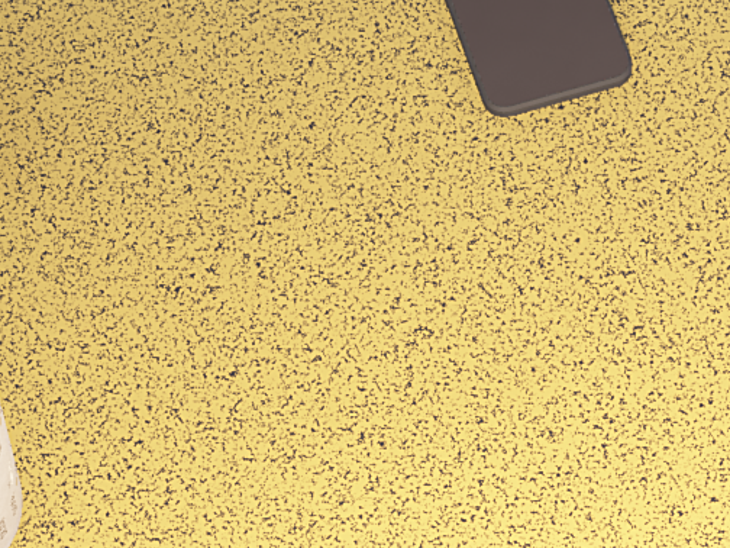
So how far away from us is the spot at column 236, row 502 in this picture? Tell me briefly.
Estimated at 162 centimetres.

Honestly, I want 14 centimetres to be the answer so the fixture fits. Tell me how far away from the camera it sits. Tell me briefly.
It's about 162 centimetres away.

